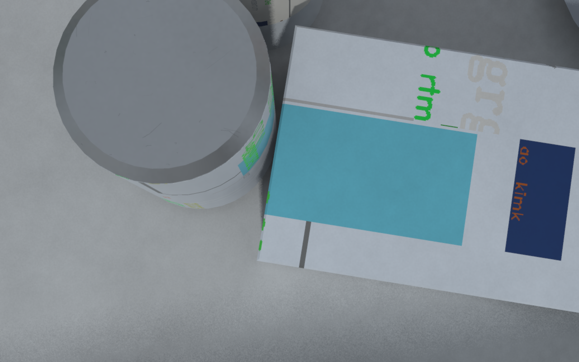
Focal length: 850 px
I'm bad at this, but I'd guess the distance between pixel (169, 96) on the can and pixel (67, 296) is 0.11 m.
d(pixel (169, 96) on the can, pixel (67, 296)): 0.15 m
